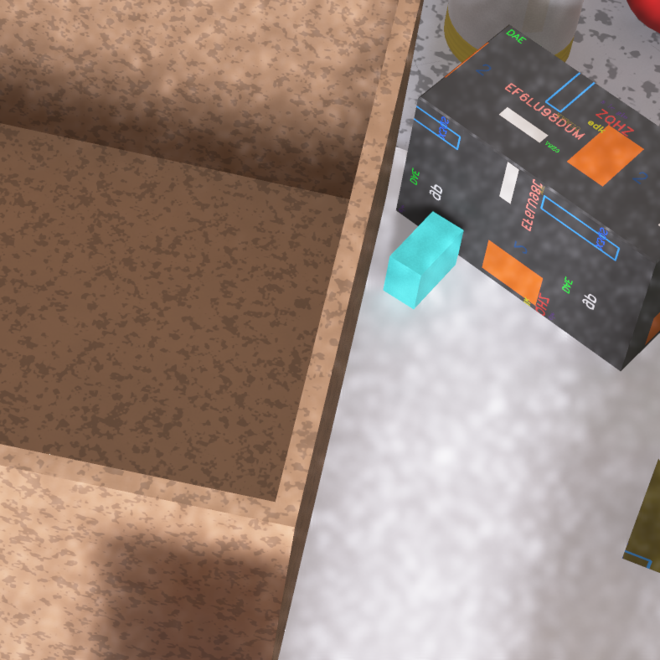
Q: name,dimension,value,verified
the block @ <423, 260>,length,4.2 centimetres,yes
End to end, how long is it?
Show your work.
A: Actual size ≈ 4.2 cm (your figure)
So the length is 4.2 cm.
